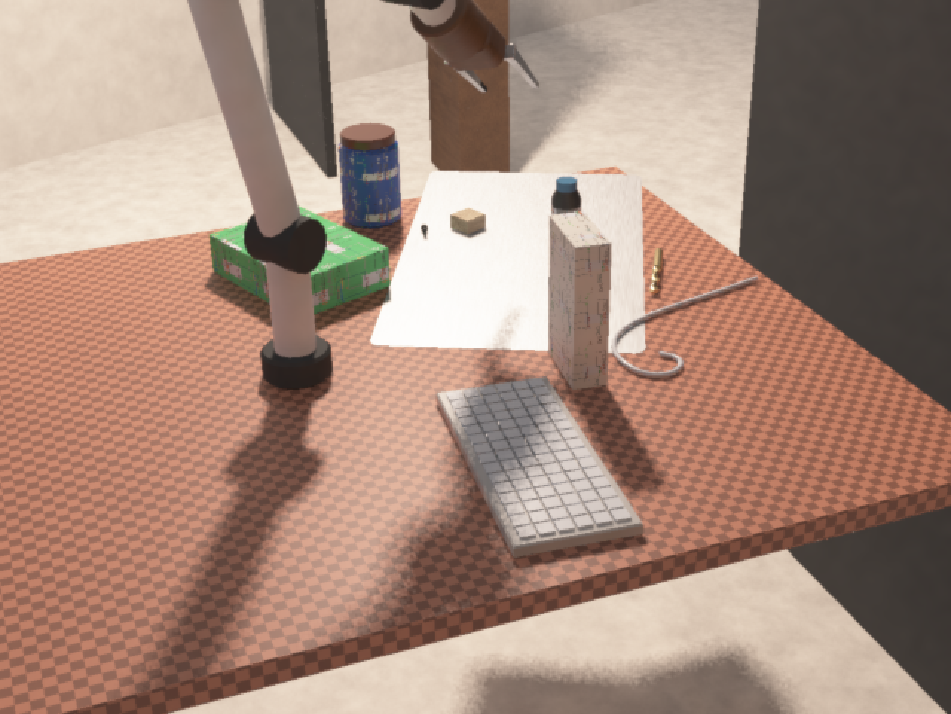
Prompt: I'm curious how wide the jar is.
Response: about 0.08 m

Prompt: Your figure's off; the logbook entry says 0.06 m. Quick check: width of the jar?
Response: 0.06 m

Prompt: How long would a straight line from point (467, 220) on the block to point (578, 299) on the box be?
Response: about 0.35 m

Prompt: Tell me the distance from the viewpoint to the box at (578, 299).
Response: about 1.08 m

